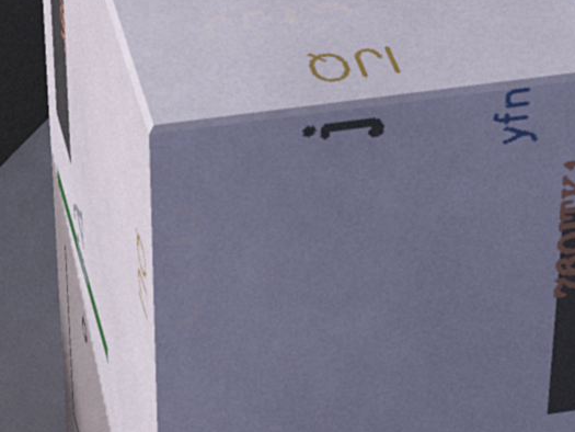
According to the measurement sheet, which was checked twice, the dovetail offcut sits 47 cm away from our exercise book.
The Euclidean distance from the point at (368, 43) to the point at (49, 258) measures 23 cm.
